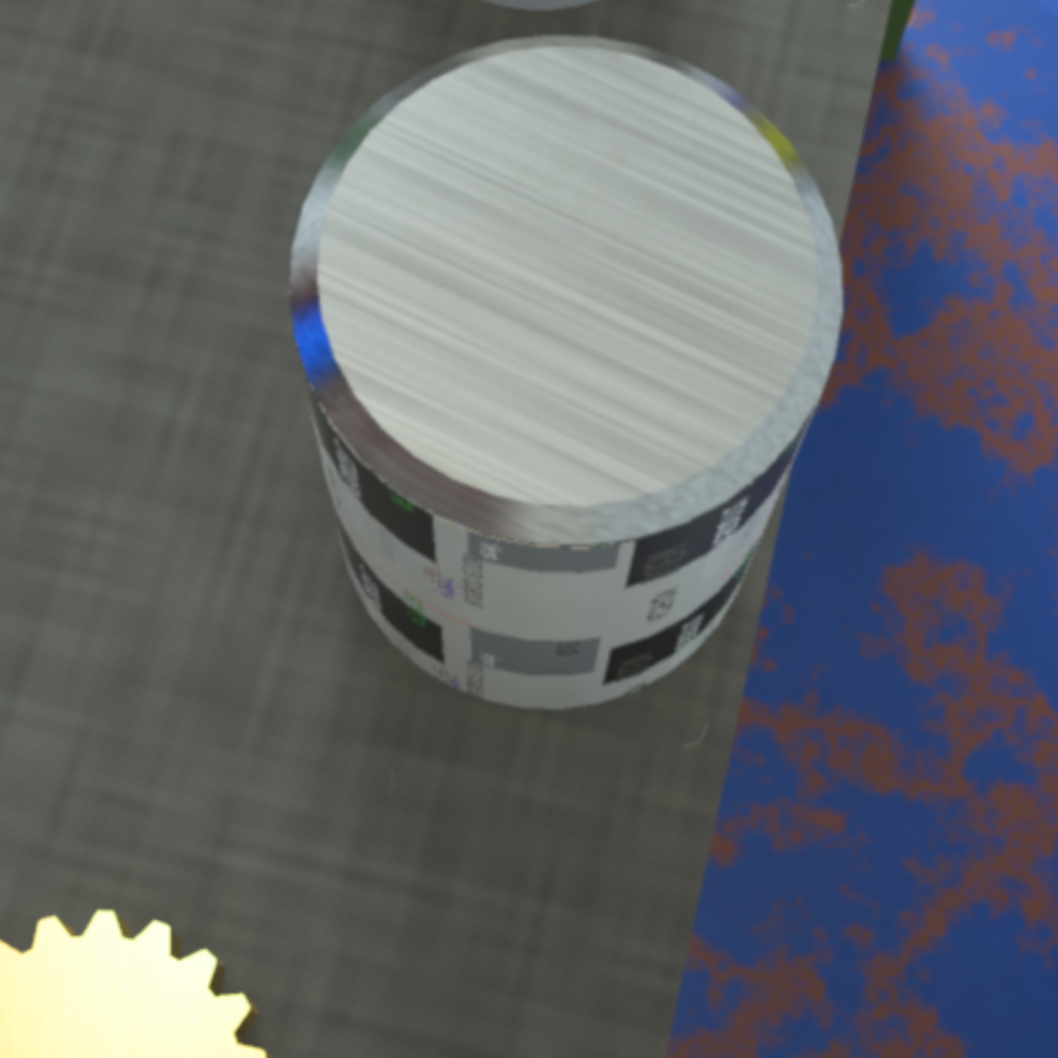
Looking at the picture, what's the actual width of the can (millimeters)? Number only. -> 71
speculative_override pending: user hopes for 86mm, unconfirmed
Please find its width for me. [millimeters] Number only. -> 71
